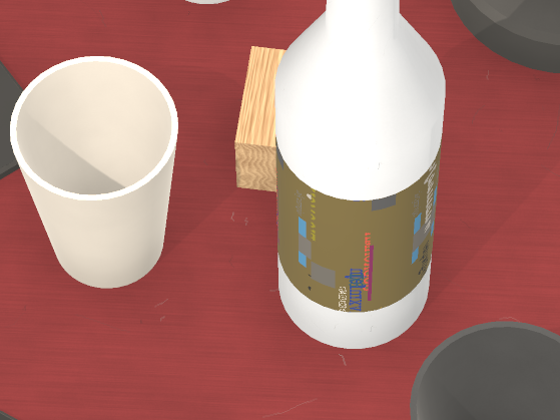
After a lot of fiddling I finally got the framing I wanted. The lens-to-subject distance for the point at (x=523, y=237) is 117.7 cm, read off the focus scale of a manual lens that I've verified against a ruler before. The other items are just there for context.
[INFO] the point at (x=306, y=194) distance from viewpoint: 105.2 cm
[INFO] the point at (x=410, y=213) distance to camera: 106.4 cm
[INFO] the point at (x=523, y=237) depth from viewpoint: 117.7 cm
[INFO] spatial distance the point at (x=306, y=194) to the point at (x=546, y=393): 13 cm
